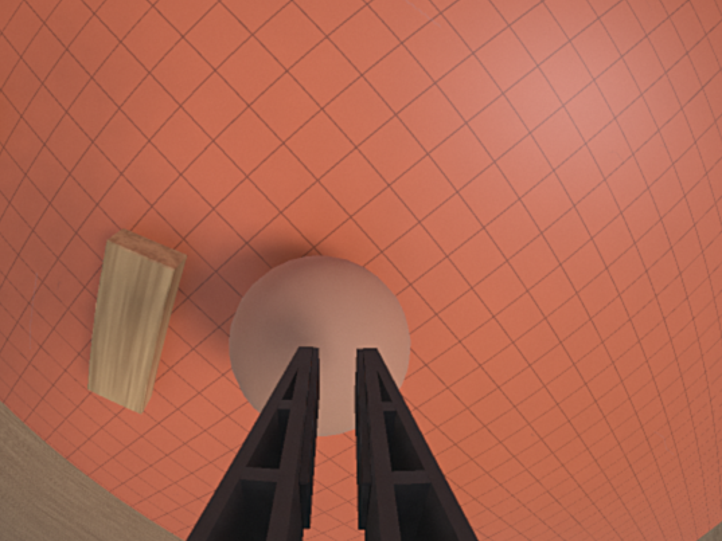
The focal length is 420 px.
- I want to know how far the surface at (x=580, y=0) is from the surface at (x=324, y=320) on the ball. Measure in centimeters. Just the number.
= 16.4
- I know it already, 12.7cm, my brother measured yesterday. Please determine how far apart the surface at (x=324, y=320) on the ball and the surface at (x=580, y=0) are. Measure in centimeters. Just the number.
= 12.7
